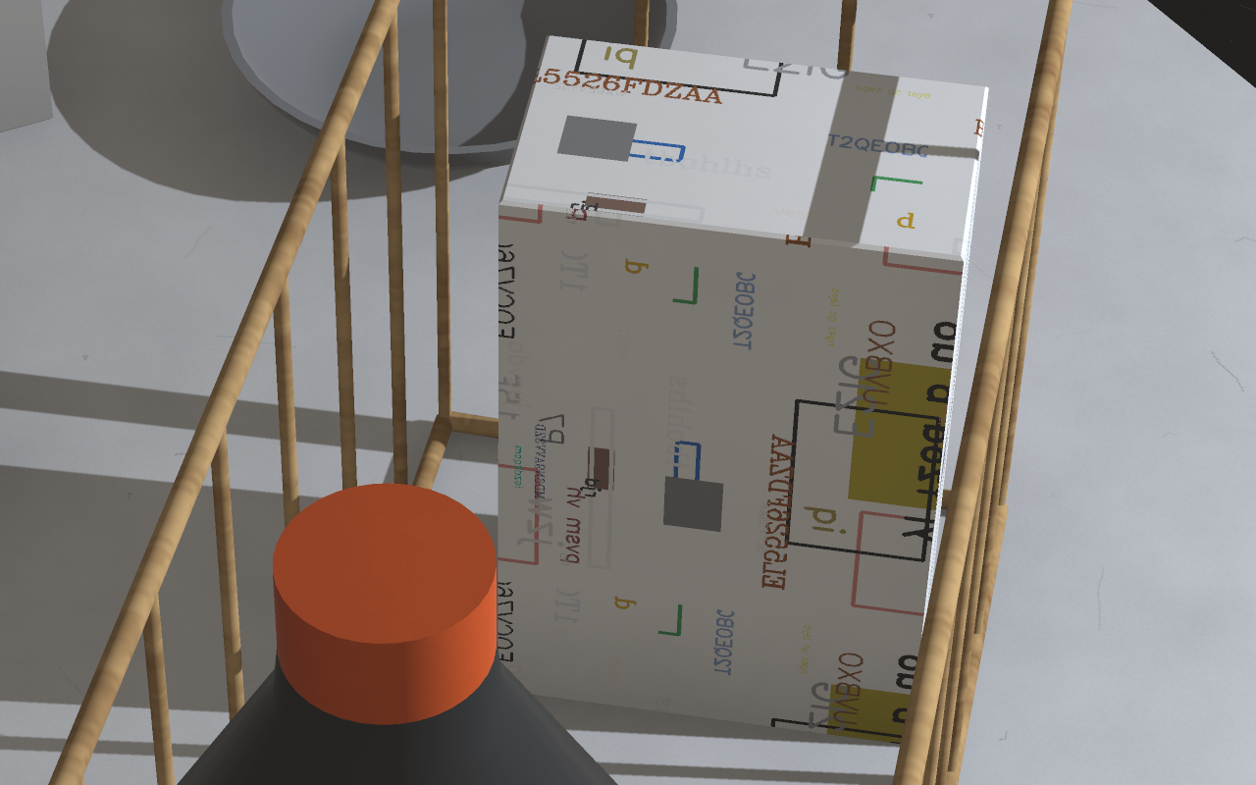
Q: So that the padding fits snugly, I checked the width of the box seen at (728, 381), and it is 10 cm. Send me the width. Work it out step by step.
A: Actual size ≈ 10.0 cm (as stated)
So the width is 10.0 cm.
